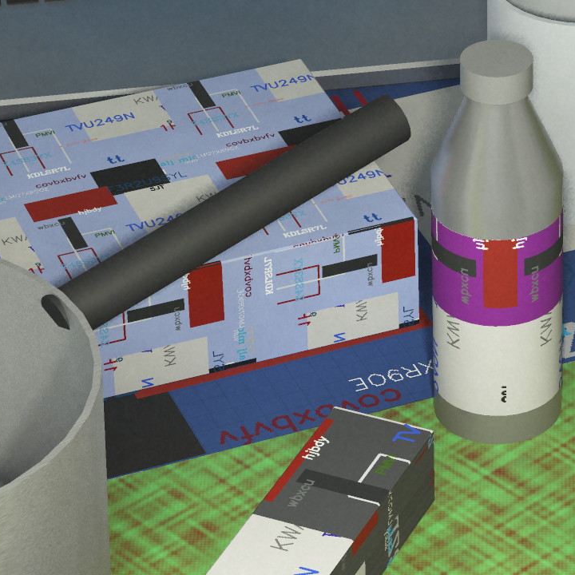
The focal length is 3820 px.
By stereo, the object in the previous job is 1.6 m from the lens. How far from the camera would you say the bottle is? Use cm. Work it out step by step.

Real size: about 5.5 cm
Opposite edges: (431, 241), (562, 241)
Apparent size = 562 - 431 = 131 px
Depth = focal length * real size / apparent size = 3820 * 5.5 / 131 = 160.4 cm
